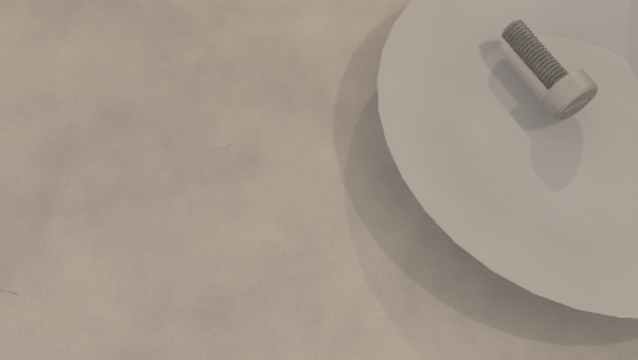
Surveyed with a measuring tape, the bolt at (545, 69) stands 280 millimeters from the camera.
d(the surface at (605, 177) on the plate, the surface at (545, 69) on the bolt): 55 millimeters.
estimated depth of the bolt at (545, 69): 280 millimeters.
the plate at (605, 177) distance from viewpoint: 271 millimeters.
